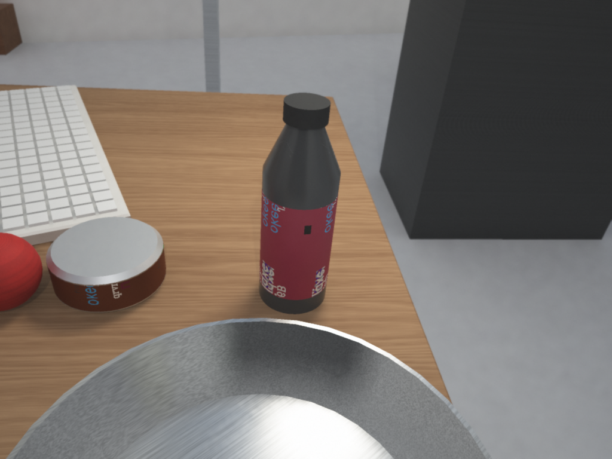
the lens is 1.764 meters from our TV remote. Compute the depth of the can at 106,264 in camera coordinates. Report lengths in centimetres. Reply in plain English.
I'd estimate 36.9 cm.
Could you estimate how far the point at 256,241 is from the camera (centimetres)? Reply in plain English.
It's 46.5 cm away.
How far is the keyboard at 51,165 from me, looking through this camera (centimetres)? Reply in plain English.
Approximately 51.6 cm.
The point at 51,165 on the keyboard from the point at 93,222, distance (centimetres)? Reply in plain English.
Approximately 14.9 cm.
